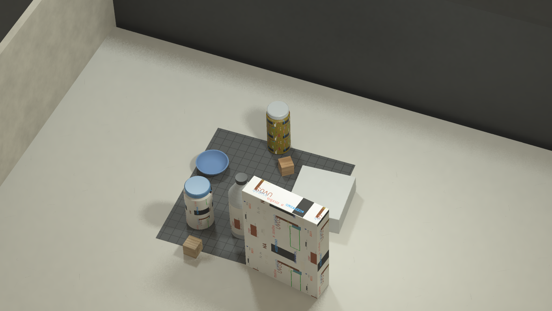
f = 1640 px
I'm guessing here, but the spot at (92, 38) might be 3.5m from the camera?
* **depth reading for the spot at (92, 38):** 4.5m.
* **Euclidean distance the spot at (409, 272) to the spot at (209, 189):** 0.5m.
